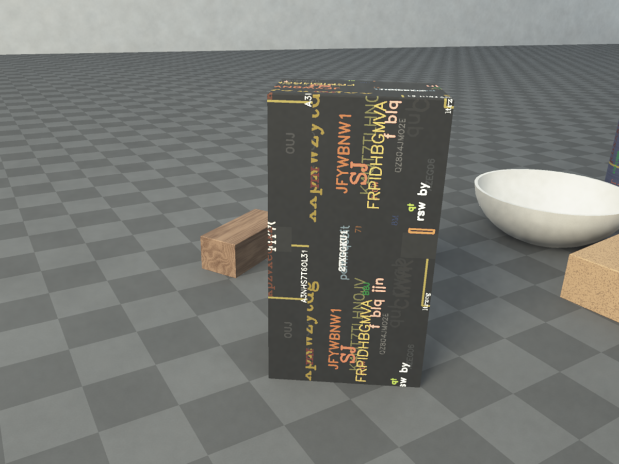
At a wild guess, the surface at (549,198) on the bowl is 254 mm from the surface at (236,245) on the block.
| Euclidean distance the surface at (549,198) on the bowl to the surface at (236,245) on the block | 367 mm. |
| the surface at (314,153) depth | 287 mm. |
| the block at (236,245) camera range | 456 mm. |
